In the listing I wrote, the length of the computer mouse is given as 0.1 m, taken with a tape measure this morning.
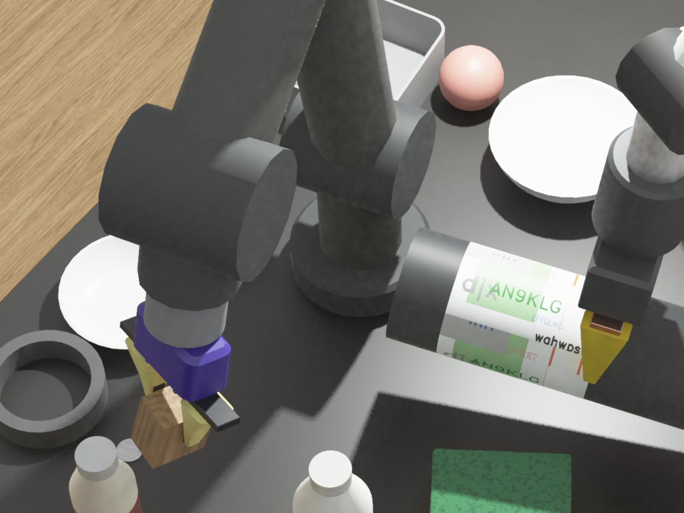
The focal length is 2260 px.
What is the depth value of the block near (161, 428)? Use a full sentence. Seen from the camera, the block near (161, 428) lies at a depth of 1.52 m.
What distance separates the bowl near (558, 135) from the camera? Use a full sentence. The camera sees the bowl near (558, 135) at a depth of 1.94 m.
